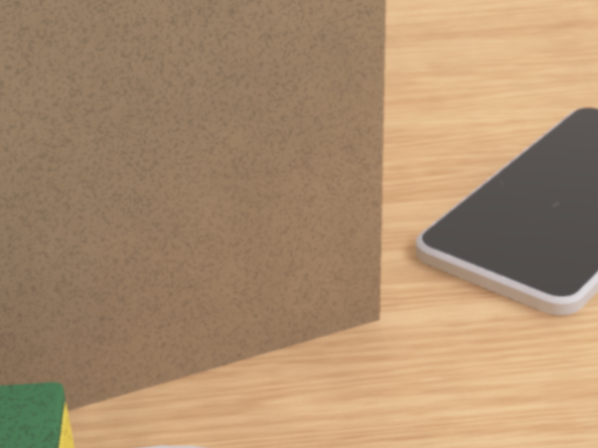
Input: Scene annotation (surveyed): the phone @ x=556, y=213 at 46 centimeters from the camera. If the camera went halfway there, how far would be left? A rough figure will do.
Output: It works out to 23 centimeters.
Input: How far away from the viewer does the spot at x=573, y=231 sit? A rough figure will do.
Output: The depth is 45 centimeters.
